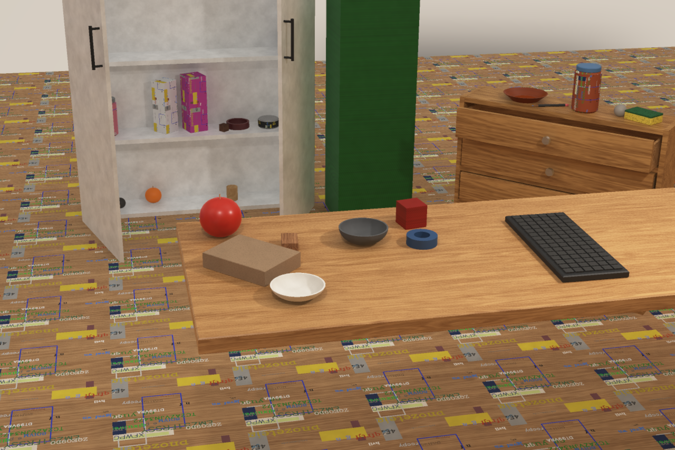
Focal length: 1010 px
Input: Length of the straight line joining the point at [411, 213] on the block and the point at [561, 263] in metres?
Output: ~0.33 metres
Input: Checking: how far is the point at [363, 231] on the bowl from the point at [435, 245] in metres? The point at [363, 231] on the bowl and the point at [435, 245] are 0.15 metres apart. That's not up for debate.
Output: 0.15 metres
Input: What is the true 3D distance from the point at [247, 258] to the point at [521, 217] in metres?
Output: ~0.59 metres
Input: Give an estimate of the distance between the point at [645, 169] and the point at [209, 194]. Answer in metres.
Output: ~1.83 metres
